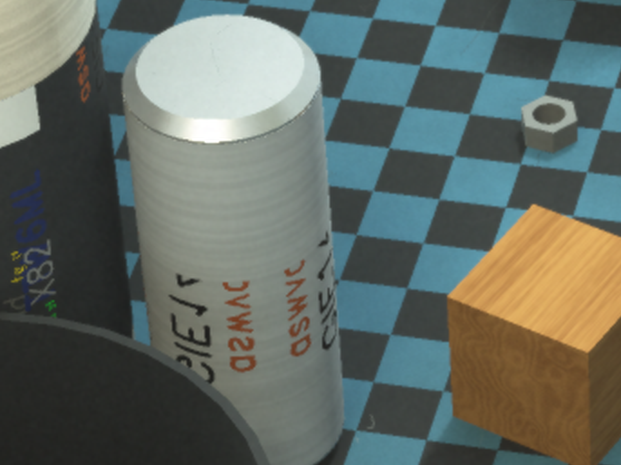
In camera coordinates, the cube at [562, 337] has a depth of 115.7 centimetres.
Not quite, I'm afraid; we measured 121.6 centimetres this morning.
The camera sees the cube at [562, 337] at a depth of 121.6 centimetres.
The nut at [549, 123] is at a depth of 136.6 centimetres.
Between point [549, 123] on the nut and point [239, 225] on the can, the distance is 21.8 centimetres.
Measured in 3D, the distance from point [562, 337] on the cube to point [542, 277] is 2.7 centimetres.
